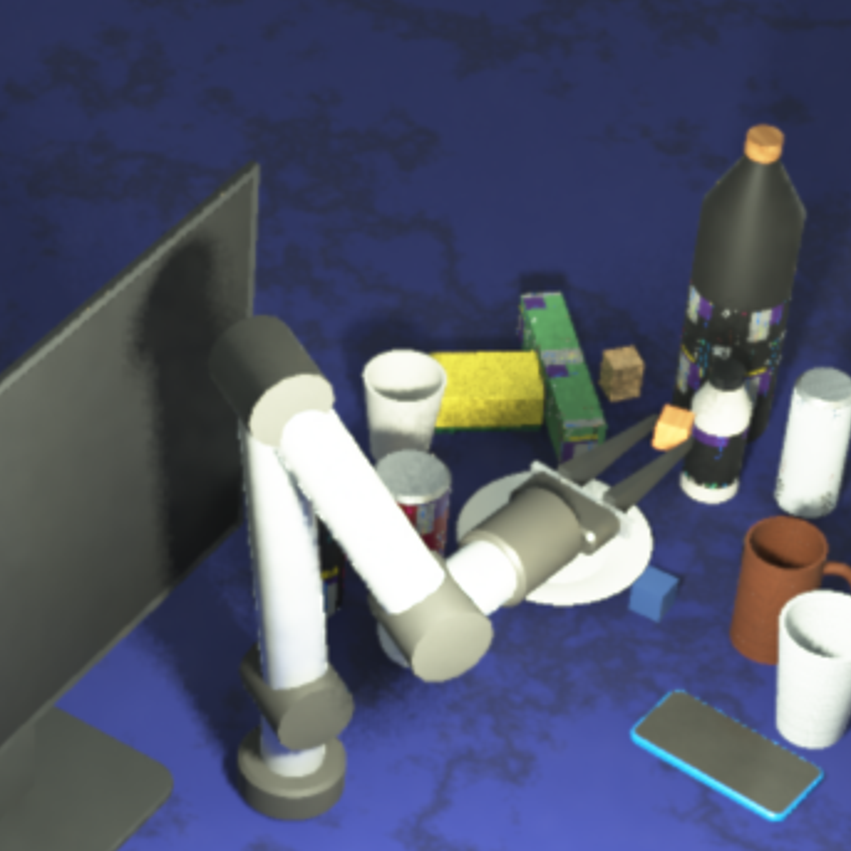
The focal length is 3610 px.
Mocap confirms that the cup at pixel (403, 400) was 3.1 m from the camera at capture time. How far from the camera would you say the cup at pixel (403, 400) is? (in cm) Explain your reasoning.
Depth ≈ 310.0 cm (as stated)
Answer: 310.0 cm
